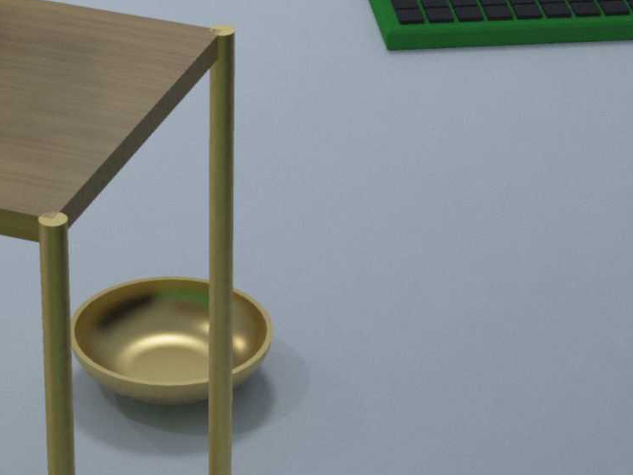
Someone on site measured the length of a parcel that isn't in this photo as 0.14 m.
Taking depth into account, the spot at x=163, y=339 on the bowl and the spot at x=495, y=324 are 0.2 m apart.
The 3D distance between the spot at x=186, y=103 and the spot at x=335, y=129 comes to 0.1 m.
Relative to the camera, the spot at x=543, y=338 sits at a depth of 1.3 m.
